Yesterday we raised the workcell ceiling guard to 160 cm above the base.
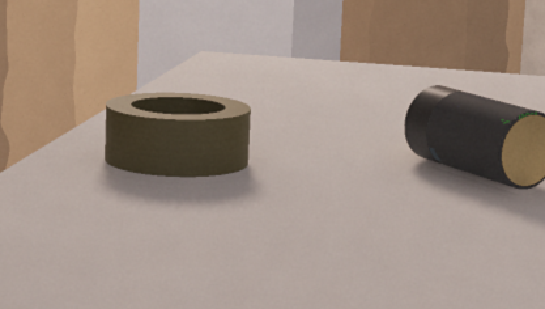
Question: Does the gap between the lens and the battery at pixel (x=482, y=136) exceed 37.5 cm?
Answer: yep

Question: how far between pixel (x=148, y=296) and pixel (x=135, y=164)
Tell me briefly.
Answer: The distance is about 13.7 cm.

